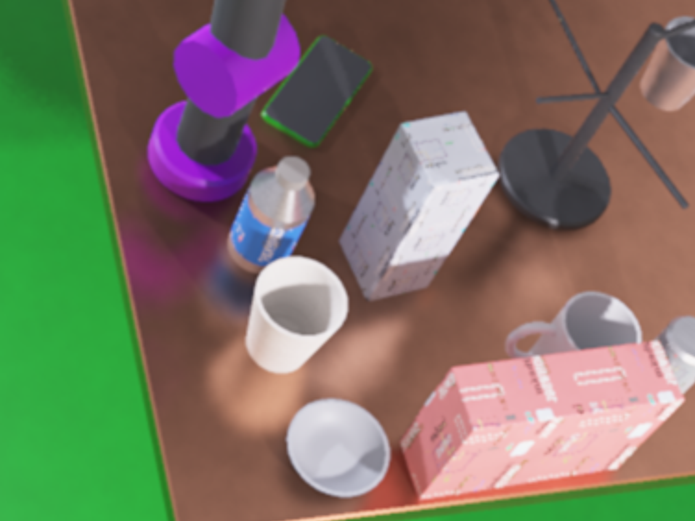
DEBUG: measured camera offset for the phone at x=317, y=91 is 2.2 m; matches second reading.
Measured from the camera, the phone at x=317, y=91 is 2.2 m away.
